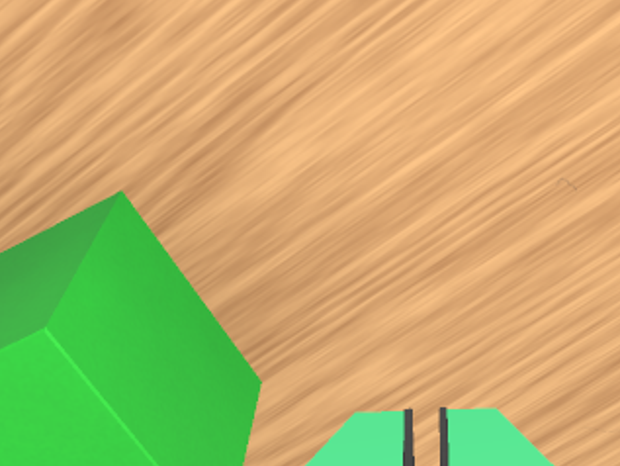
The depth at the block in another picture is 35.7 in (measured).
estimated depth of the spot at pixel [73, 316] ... 5.7 in
